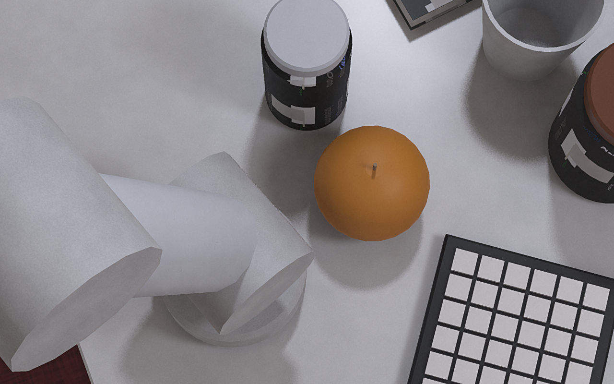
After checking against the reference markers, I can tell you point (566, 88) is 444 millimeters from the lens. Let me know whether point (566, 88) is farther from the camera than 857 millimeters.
no
